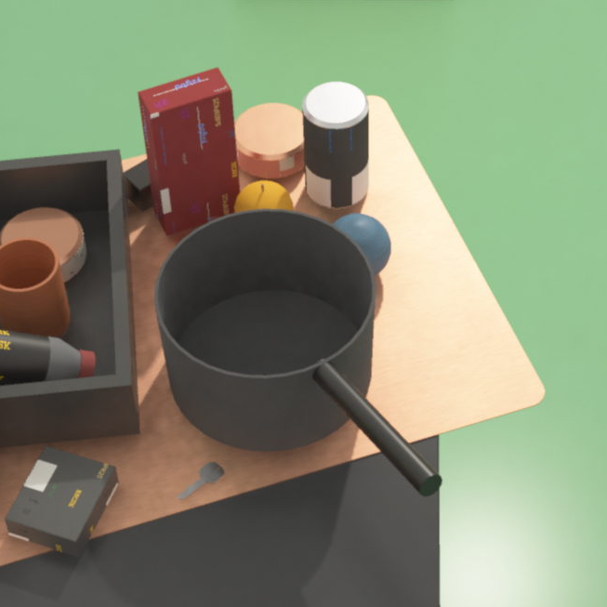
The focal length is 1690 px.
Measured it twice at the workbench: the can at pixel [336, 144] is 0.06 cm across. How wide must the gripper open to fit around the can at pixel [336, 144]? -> 0.06 cm can't be right. It looks like about 0.06 meters.
